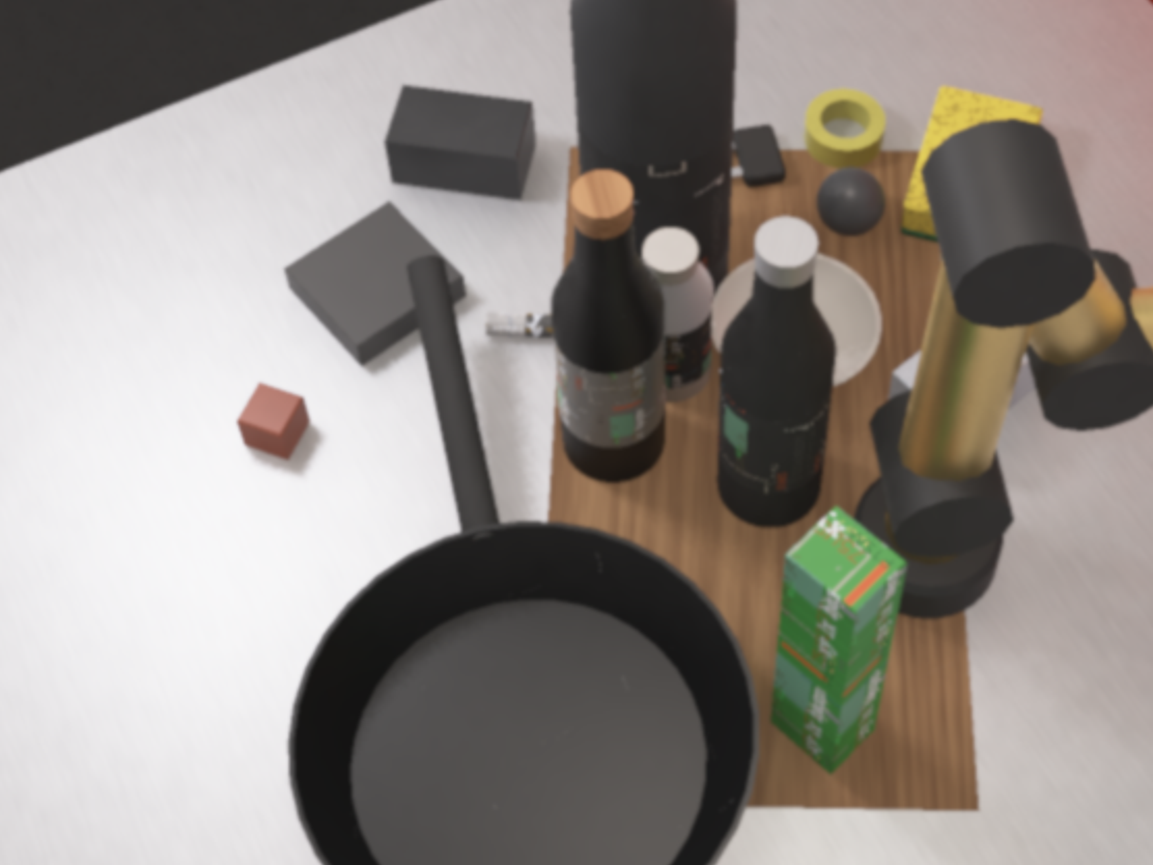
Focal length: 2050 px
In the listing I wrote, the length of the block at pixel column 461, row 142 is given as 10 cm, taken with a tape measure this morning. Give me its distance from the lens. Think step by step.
Actual size = 10.0 cm (as stated)
Edges: (389, 132), (533, 152)
Apparent size = √((533 − 389)² + (152 − 132)²) = 145 px
Depth = focal length × actual size ÷ apparent size = 2050 × 10.0 ÷ 145 = 141.4 cm
